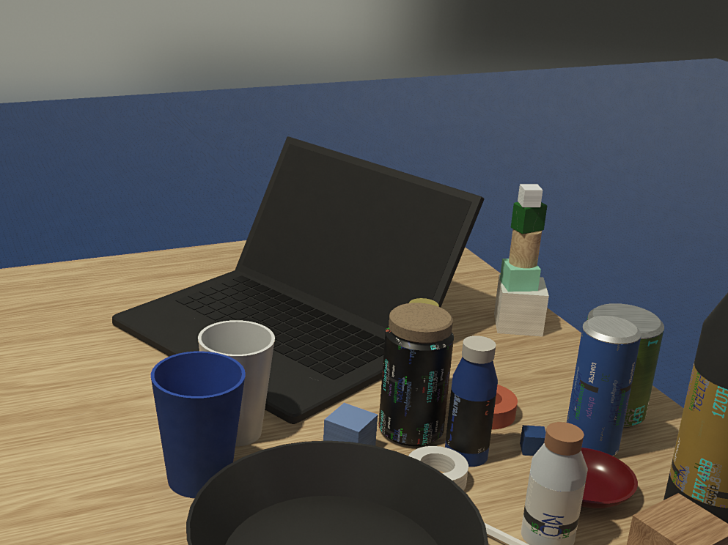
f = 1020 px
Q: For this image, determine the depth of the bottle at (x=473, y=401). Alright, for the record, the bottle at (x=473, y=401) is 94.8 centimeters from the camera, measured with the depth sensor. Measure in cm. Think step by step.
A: Depth ~ 94.8 cm, as given
No estimate is needed, so the answer is 94.8 cm.
